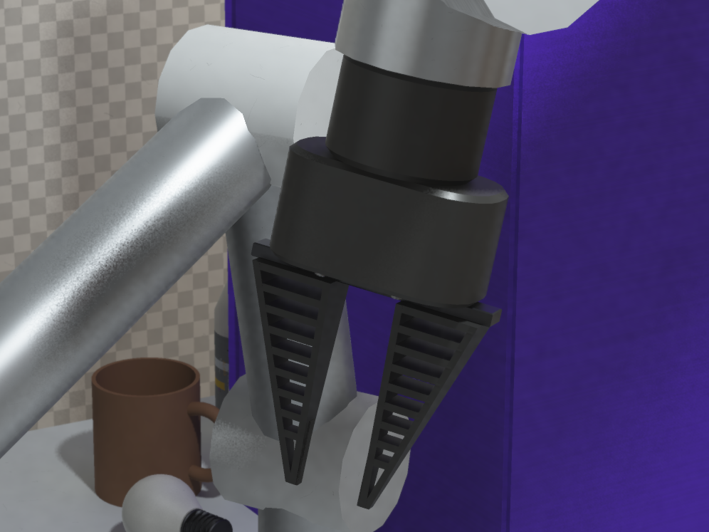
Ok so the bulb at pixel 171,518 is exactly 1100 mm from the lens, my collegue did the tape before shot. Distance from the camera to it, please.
1100 mm
